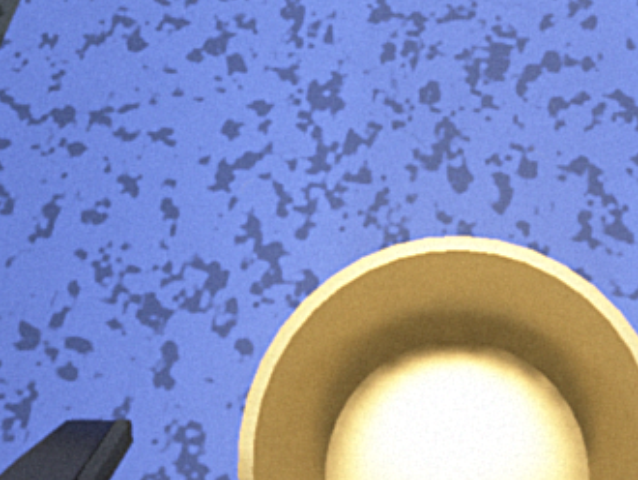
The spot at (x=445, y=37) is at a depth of 31 centimeters.
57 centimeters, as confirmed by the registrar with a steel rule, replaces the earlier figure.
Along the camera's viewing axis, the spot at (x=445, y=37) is 57 centimeters out.
